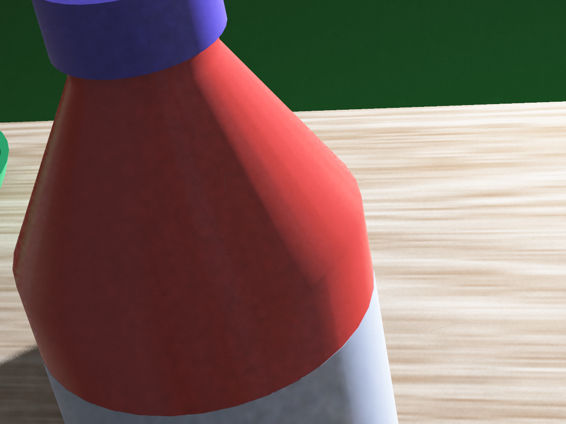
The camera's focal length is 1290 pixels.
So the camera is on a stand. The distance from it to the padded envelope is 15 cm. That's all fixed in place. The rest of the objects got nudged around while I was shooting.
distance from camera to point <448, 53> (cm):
288.6
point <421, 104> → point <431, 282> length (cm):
235.2
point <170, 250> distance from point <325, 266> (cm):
2.7
